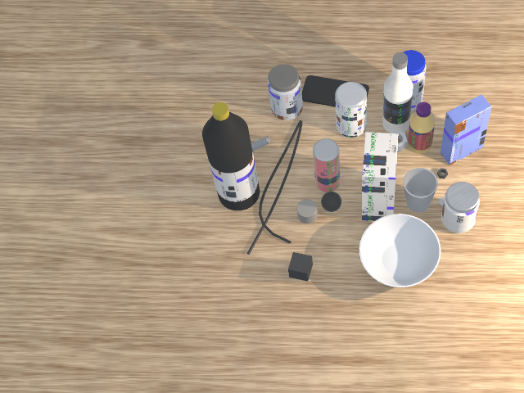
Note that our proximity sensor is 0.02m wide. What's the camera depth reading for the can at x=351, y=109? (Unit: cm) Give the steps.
Physical span ≈ 6.3 cm
Endpoints: (336, 109), (366, 109)
Apparent span = 366 - 336 = 30 px
Focal length ≈ 950 px
Depth = focal length · physical span / apparent span = 950 · 6.3 / 30 = 199.5 cm
